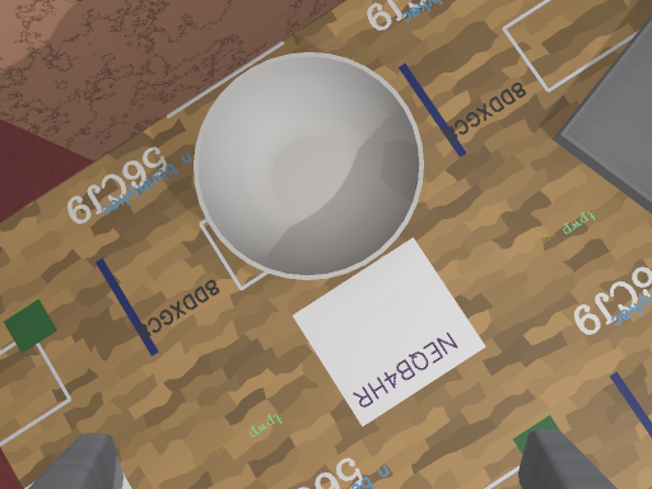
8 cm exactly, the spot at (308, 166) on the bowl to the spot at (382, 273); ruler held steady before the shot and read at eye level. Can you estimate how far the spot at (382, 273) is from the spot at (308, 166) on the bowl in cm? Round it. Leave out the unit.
8
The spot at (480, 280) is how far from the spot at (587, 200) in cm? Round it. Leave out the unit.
8
